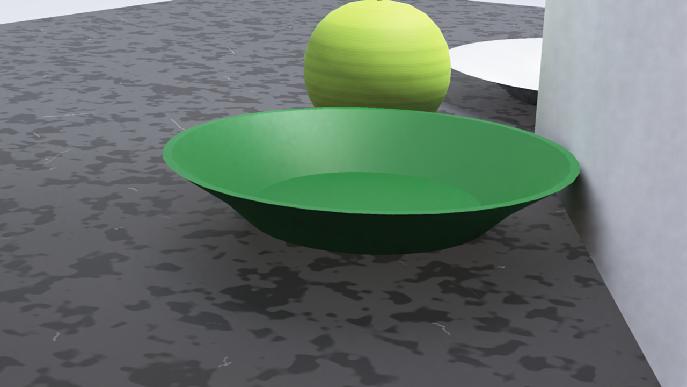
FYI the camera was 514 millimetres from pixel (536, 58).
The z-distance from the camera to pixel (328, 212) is 247 millimetres.
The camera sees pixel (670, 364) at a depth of 201 millimetres.
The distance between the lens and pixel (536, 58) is 514 millimetres.
